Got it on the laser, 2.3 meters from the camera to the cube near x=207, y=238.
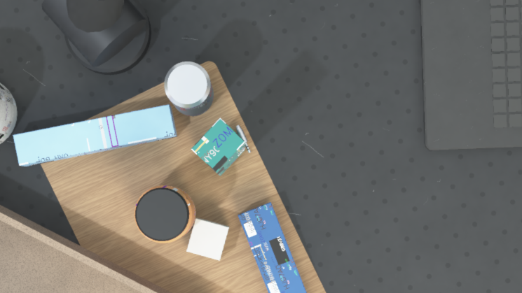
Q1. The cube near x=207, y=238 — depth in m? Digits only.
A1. 2.3

